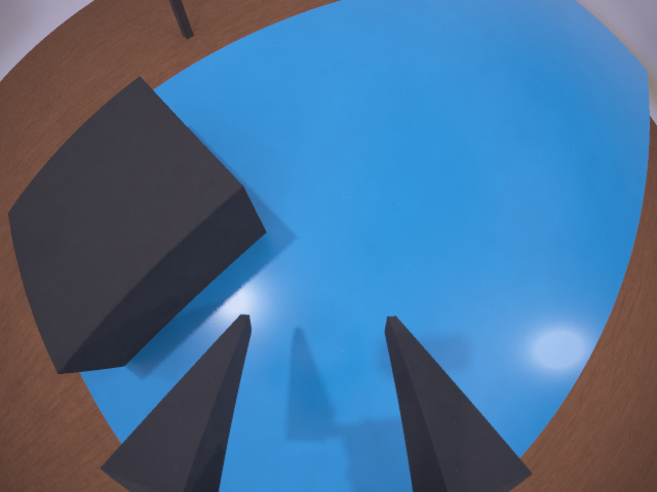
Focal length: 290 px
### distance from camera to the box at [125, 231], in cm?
15 centimeters

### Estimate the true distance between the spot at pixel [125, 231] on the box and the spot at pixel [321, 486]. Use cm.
25 centimeters

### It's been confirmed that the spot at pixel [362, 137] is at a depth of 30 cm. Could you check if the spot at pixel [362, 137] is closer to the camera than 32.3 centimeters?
Yes

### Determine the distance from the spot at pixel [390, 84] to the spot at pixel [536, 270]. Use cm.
28.6 centimeters

